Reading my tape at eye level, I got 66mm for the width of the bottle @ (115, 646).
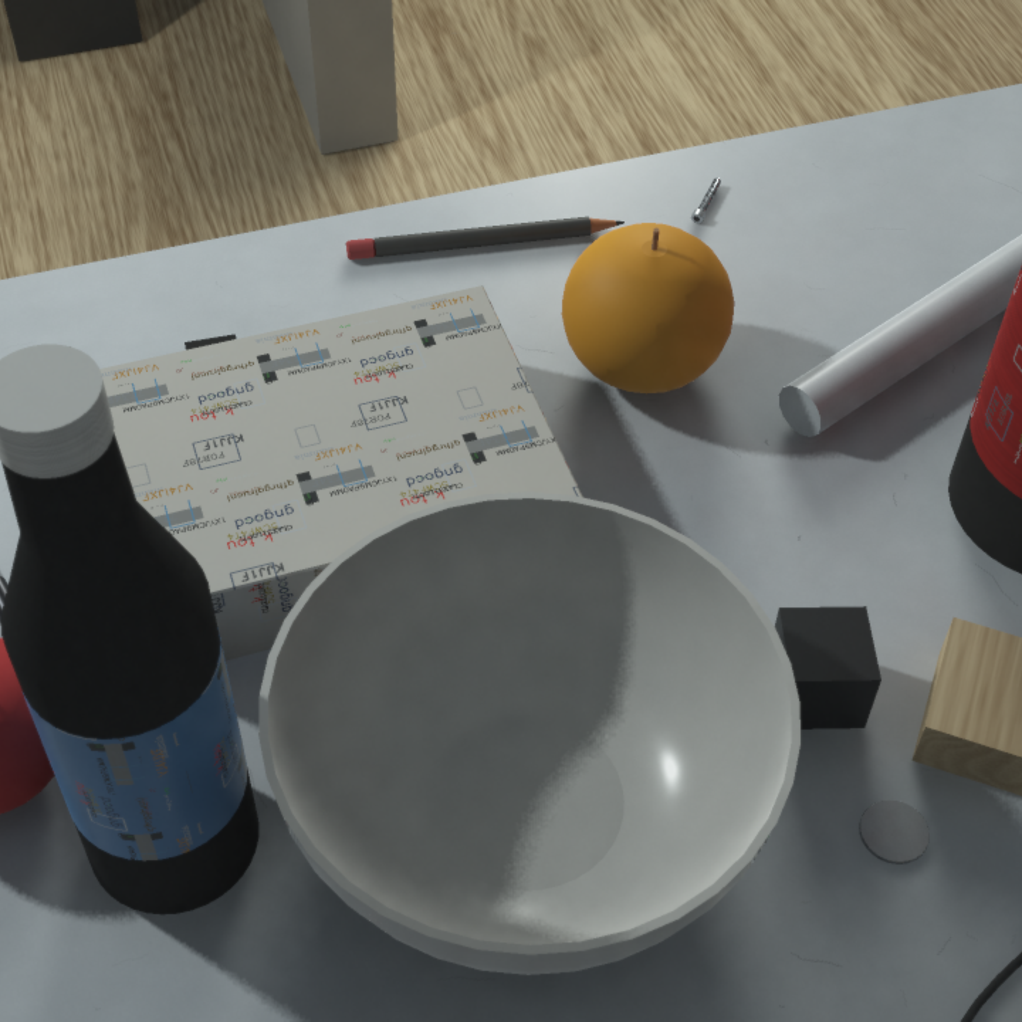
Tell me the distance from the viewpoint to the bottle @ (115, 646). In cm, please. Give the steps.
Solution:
Real size = 6.6 cm (given)
Edge pixels: (13, 665), (210, 590)
Apparent size = √((210 − 13)² + (665 − 590)²) = 211 px
Focal length ≈ 1630 px
Depth = focal length × real size / apparent size = 1630 × 6.6 / 211 = 51.0 cm
